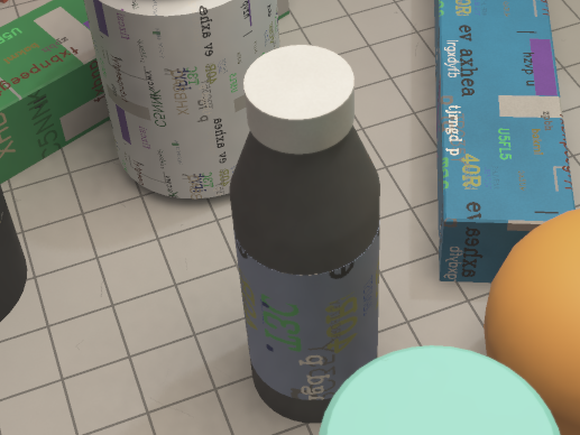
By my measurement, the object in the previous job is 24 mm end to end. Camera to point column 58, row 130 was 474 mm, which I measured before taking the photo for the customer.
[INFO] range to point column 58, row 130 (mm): 474
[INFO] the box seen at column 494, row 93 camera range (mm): 440
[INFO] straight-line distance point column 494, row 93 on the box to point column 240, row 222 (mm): 158
